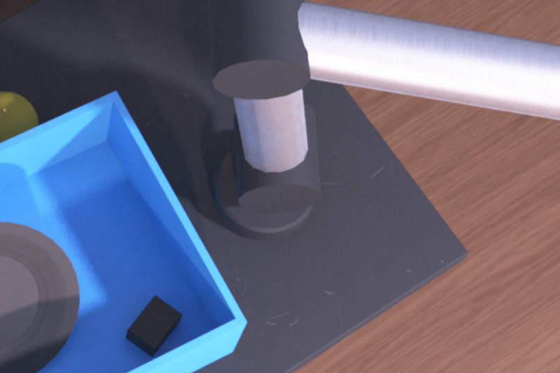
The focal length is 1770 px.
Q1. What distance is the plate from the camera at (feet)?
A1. 6.3

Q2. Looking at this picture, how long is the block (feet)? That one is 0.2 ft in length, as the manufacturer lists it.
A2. 0.2

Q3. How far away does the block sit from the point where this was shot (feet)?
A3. 6.8

